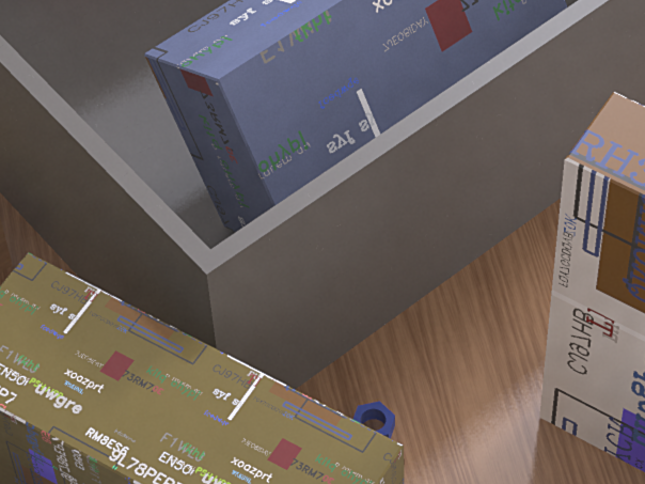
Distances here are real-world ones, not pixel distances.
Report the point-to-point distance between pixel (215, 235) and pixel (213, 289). 14.5 centimetres.
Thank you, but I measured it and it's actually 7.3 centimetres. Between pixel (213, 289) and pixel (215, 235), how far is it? 7.3 centimetres.
